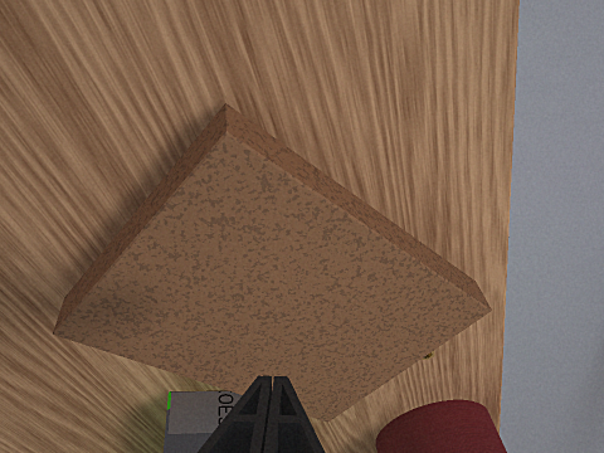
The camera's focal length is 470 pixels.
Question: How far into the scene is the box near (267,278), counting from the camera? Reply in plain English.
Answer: It's 20.8 centimeters away.

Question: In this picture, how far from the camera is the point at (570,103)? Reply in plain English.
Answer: About 129.6 centimeters from the camera.

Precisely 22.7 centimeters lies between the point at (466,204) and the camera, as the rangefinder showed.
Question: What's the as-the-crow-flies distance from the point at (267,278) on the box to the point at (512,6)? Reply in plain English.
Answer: Straight line: 14.3 centimeters.

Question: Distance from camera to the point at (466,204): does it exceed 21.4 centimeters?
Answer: Yes

